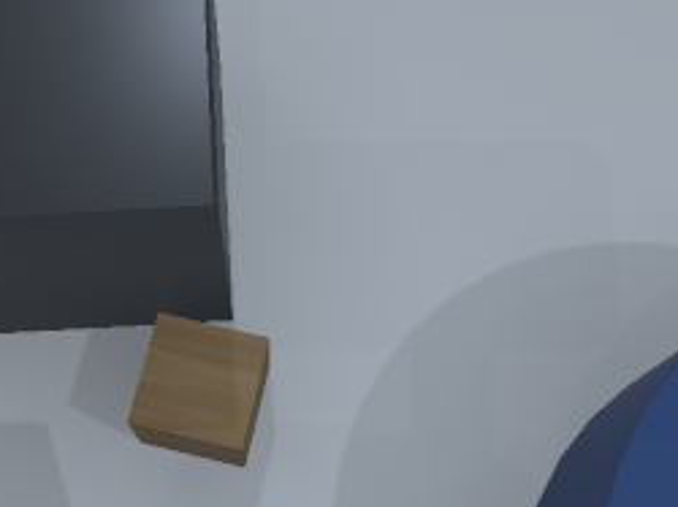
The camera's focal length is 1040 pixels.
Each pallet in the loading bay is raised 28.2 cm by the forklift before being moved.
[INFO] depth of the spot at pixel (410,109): 21.9 cm
